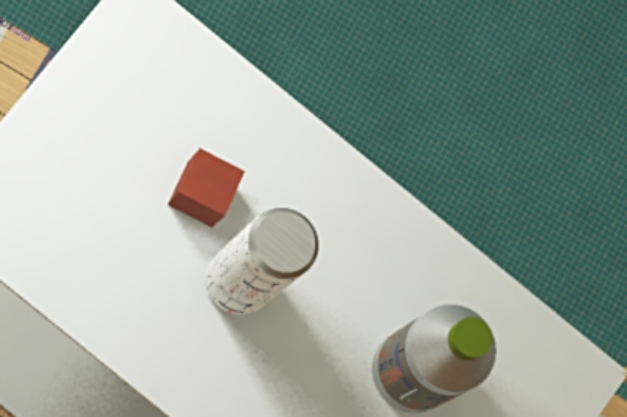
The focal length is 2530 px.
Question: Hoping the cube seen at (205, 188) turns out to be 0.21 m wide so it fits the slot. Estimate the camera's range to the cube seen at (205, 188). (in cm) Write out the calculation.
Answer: True span ~ 4.2 cm
Edges: (181, 175), (231, 200)
Span in the image = sqrt((231 - 181)**2 + (200 - 175)**2) = 56 px
Depth = focal length * true span / span in the image = 2530 * 4.2 / 56 = 189.8 cm
